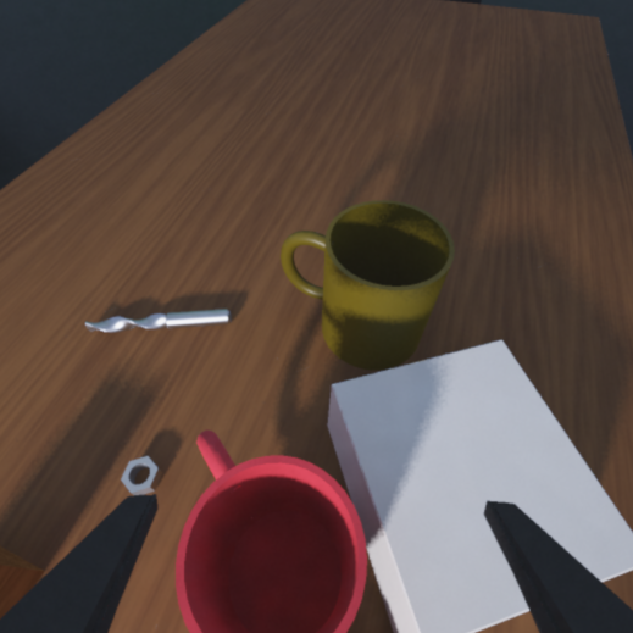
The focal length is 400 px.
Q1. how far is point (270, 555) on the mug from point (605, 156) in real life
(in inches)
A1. approximately 21.4 in

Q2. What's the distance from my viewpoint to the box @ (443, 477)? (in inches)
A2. approximately 7.8 in

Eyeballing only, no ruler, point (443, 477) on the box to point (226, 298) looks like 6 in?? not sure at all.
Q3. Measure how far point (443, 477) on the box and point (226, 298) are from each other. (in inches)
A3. approximately 8.7 in

